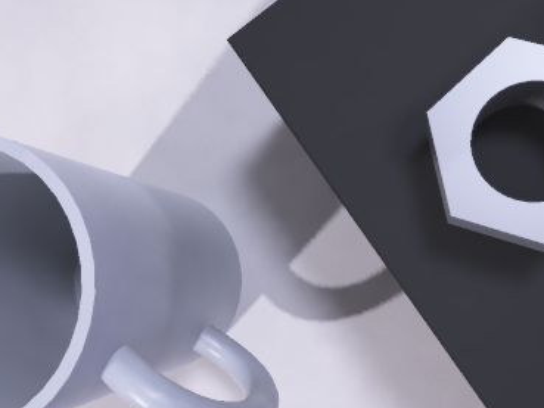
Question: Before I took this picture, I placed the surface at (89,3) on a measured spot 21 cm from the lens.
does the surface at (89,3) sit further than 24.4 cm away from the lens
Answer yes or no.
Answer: No.

